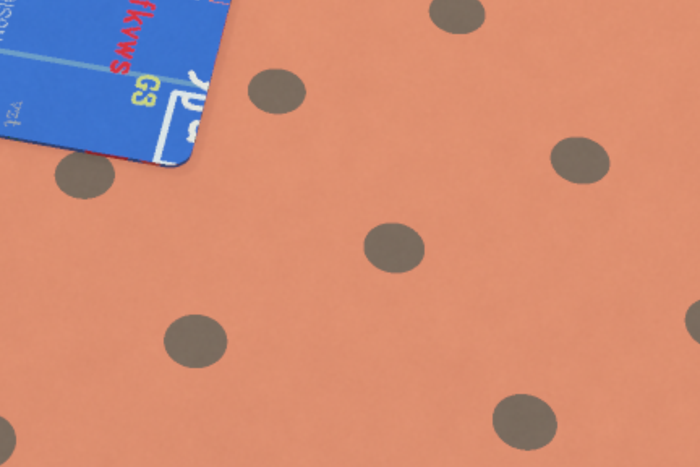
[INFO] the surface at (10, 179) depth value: 330 mm
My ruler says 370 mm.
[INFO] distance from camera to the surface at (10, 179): 370 mm
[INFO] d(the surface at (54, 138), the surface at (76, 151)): 4 mm
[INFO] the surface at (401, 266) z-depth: 366 mm
